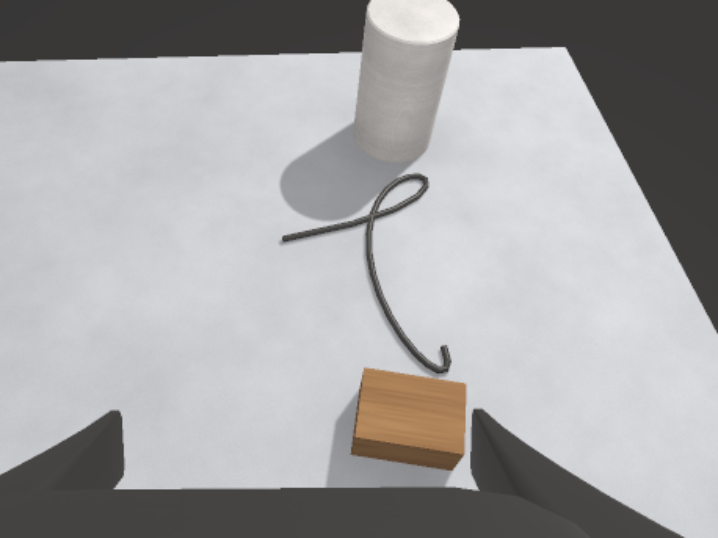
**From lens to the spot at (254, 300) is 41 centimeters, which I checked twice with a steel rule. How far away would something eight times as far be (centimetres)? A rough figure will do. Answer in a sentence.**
That would be 328 centimeters.

